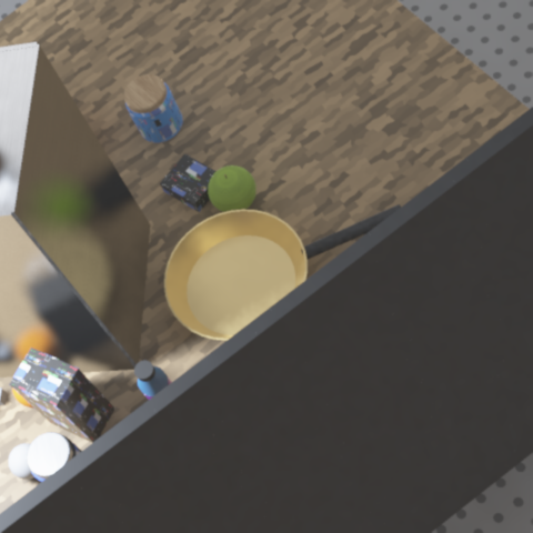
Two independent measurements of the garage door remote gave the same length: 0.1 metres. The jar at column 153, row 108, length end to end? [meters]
0.12
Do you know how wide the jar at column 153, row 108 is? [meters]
0.08
